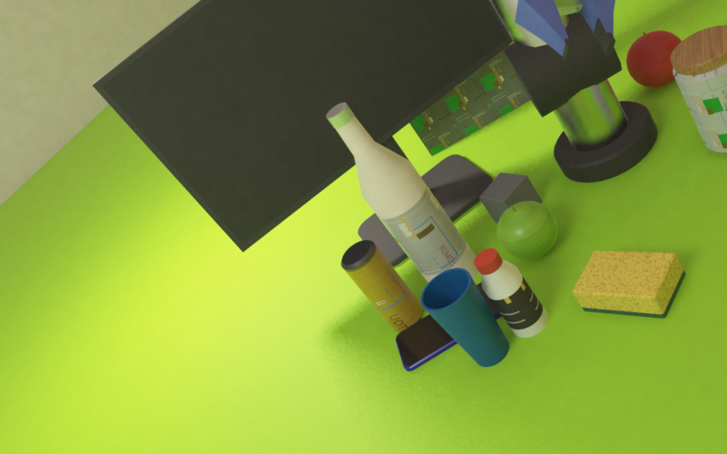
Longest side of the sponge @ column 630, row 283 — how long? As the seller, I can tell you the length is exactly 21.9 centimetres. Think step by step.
Real size ≈ 21.9 cm (given)
There's nothing to calculate: the length is 21.9 cm.
